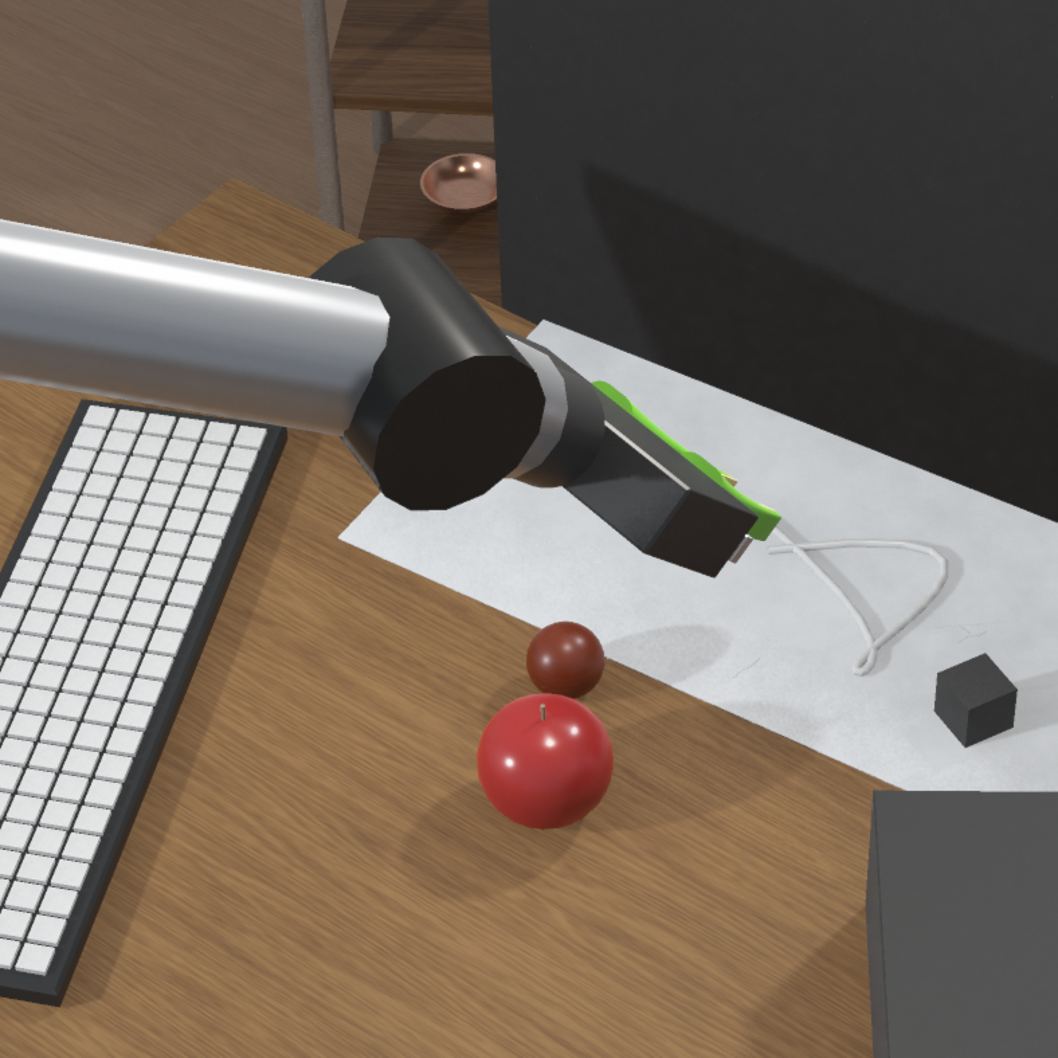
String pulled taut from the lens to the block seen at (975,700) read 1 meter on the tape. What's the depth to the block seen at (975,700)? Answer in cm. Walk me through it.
Distance = 100.0 cm (as stated)
No estimate is needed, so the answer is 100.0 cm.
